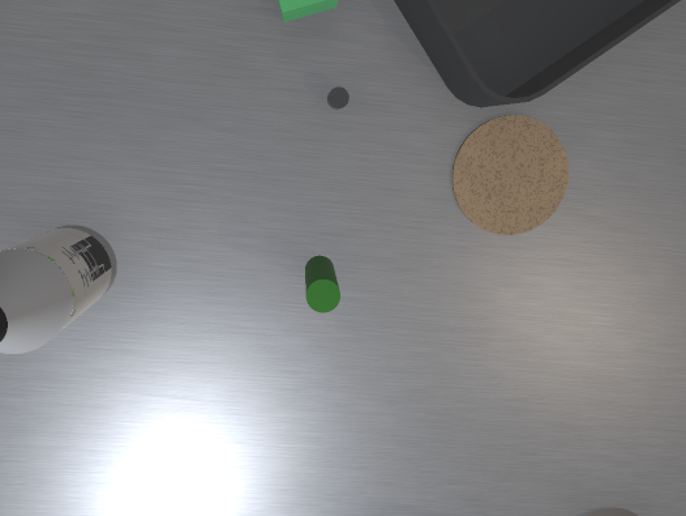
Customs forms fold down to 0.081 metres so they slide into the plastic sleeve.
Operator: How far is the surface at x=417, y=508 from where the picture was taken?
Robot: 0.559 metres.
